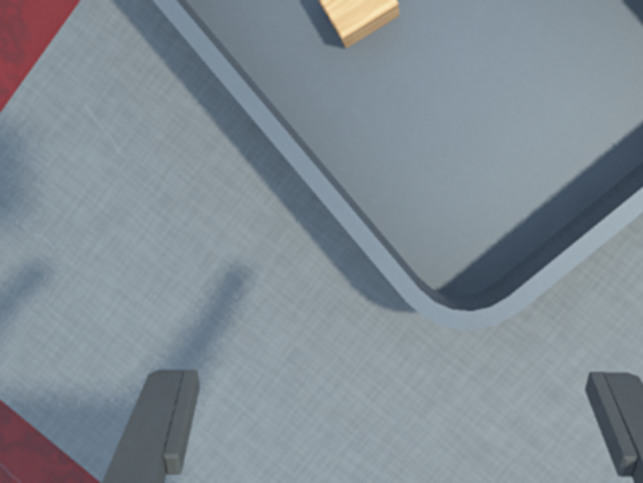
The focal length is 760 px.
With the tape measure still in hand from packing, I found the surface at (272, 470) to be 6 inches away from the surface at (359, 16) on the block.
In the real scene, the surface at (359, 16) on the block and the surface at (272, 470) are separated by 6 inches, point to point.
